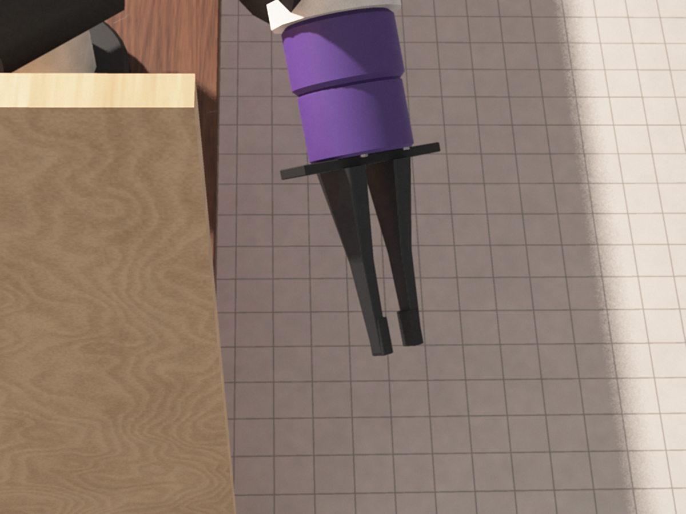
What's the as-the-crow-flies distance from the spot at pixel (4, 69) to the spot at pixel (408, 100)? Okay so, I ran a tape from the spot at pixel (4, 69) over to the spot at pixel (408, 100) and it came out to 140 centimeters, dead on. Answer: 140 centimeters
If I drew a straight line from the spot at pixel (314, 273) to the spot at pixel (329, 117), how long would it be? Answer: Roughly 143.4 centimeters
